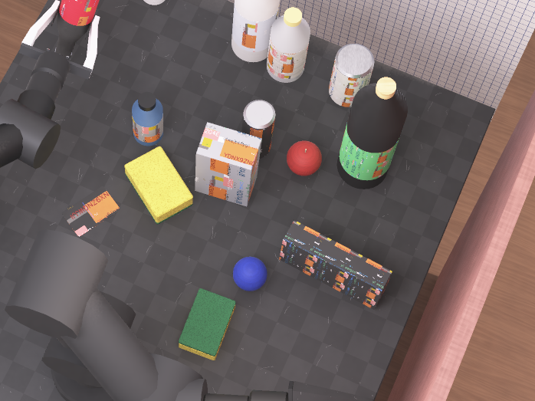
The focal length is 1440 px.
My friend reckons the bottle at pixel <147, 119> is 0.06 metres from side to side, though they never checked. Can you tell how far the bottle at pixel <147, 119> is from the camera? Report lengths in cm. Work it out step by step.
True size ≈ 5.0 cm
Edges: (132, 118), (162, 118)
Apparent size = 162 - 132 = 30 px
Depth = focal length × true size / apparent size = 1440 × 5.0 / 30 = 240.0 cm
